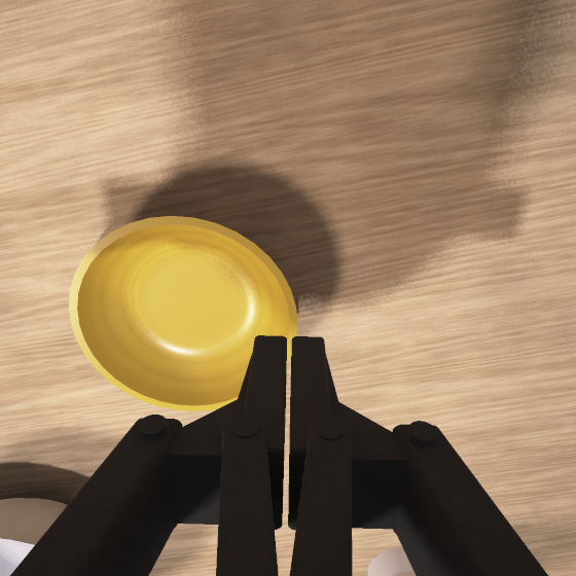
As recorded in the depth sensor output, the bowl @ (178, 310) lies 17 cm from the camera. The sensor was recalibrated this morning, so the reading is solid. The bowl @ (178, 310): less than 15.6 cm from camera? No.
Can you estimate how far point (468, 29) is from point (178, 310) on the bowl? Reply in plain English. A straight line from point (178, 310) on the bowl to point (468, 29) would be 12.5 cm long.
